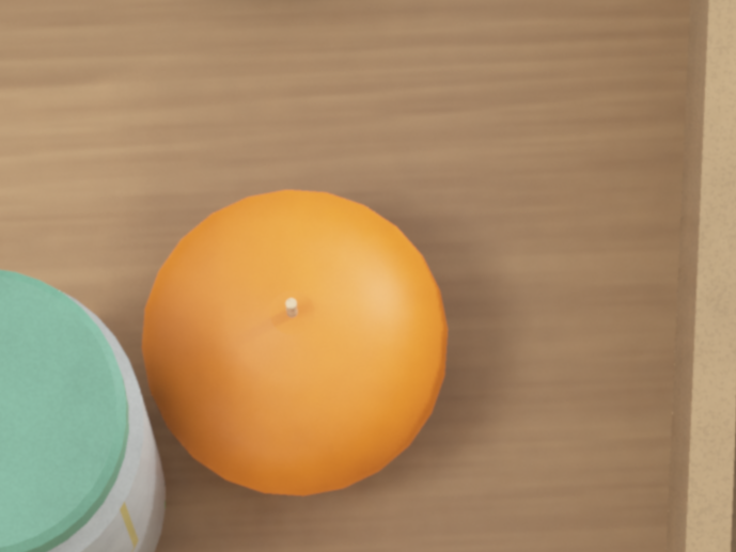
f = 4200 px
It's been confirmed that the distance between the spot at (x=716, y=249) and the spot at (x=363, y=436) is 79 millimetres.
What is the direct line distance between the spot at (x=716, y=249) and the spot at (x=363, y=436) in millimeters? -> 79
